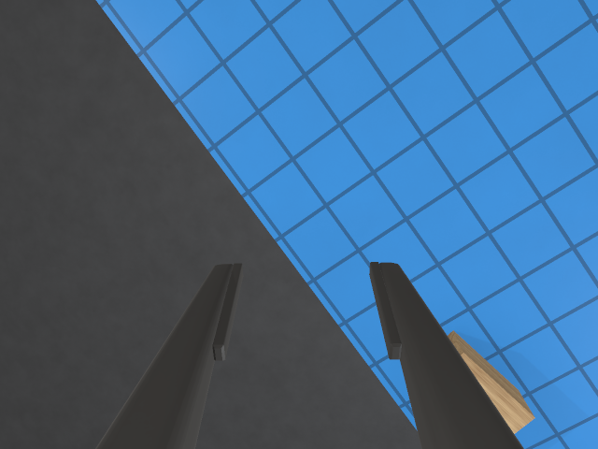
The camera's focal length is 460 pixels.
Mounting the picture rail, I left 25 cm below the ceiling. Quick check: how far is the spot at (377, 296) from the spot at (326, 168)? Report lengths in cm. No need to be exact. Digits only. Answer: 16
